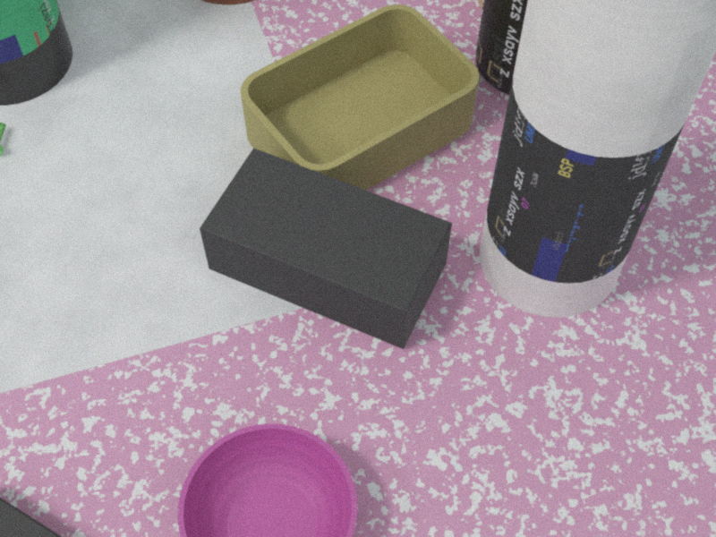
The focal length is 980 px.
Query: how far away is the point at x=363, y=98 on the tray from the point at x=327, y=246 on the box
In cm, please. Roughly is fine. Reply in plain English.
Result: It's about 16cm.
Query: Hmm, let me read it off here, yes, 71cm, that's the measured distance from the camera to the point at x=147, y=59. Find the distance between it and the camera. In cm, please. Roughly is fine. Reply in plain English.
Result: Depth: 71cm.
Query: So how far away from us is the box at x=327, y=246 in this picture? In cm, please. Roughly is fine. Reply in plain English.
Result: The depth is 57cm.
